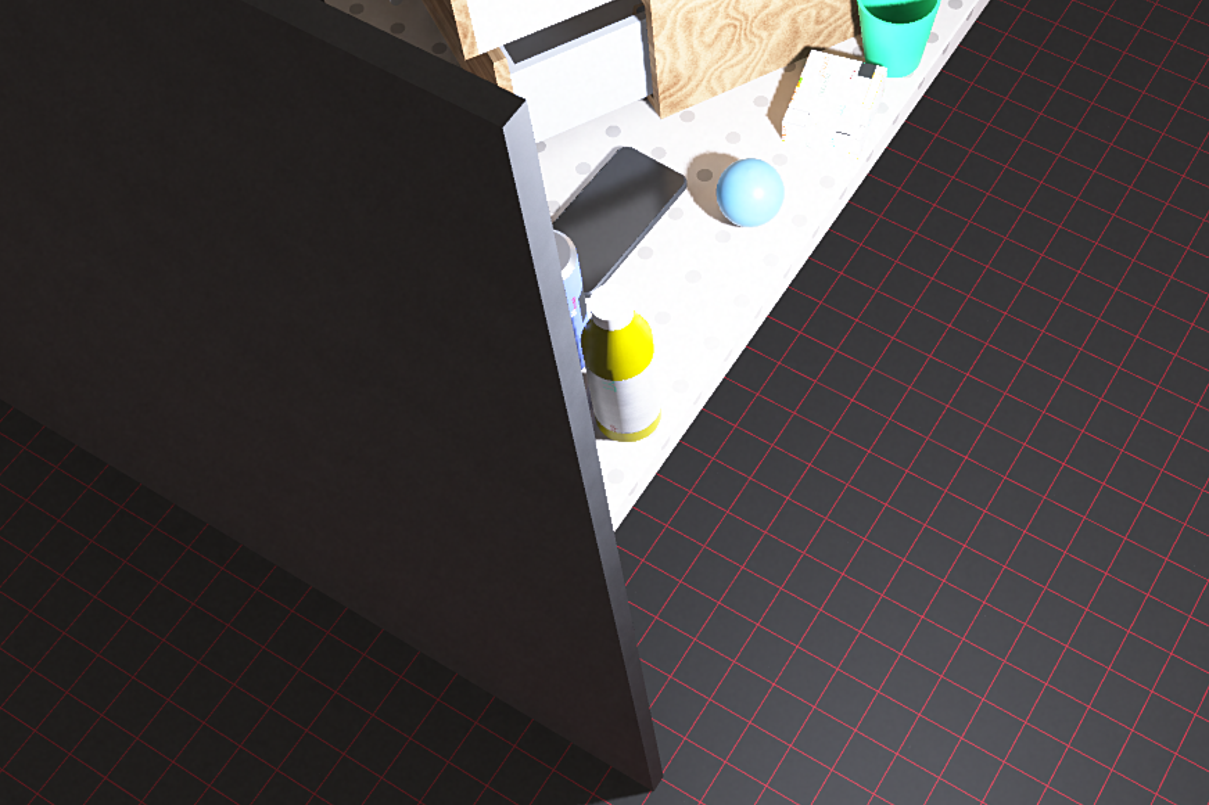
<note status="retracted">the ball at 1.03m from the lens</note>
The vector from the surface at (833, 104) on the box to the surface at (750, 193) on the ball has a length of 0.13m.
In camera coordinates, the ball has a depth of 1.27m.
